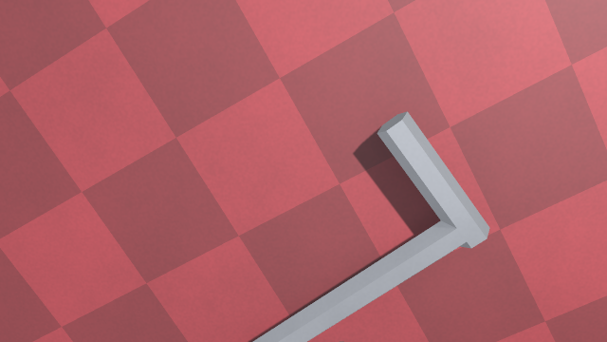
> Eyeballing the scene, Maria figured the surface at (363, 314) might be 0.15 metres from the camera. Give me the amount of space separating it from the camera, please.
0.12 metres
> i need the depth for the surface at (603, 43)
0.099 metres
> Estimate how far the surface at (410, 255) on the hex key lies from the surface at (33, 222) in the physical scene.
0.091 metres
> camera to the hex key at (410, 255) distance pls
0.107 metres
